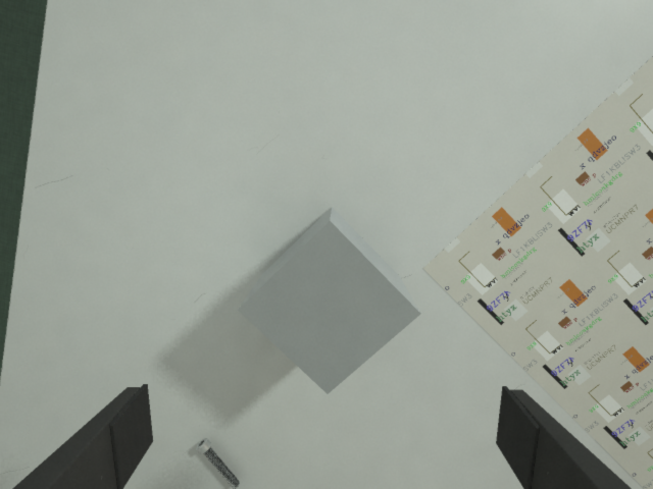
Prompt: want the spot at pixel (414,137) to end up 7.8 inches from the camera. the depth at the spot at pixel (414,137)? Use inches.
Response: 7 inches

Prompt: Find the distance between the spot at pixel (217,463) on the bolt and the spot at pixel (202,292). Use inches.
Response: 3.9 inches

